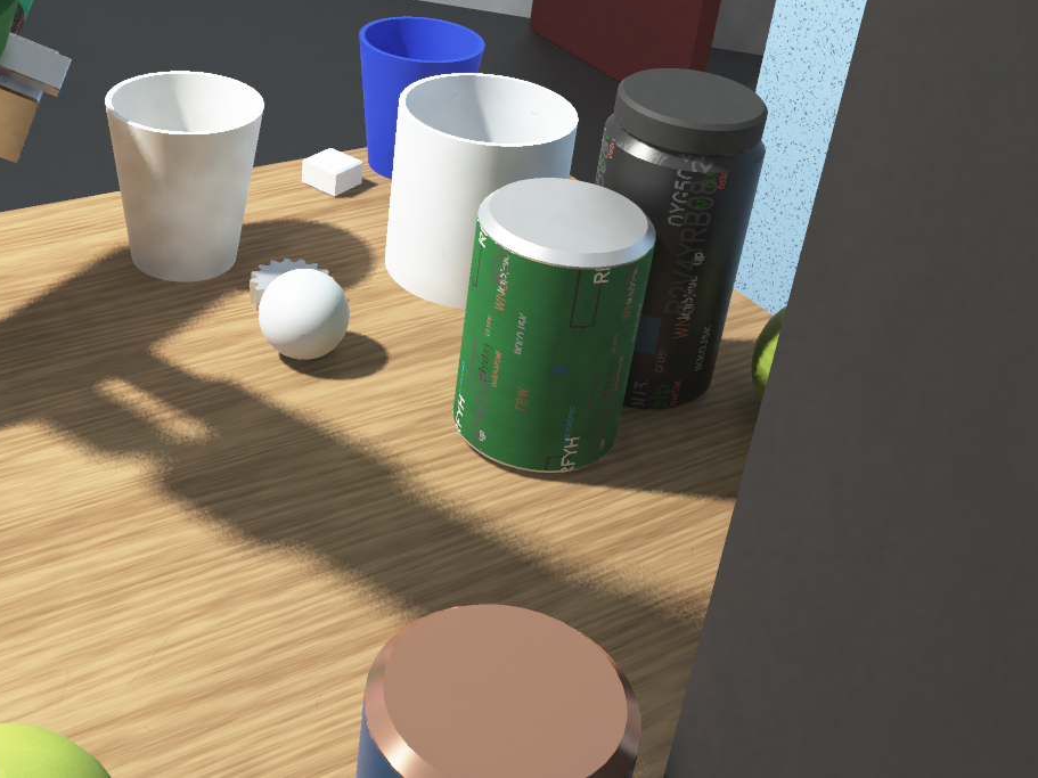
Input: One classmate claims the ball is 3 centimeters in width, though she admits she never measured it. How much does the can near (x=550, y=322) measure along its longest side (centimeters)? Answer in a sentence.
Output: It's 12.5 centimeters long.
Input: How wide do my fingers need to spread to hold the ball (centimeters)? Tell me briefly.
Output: About 4.1 centimeters across.
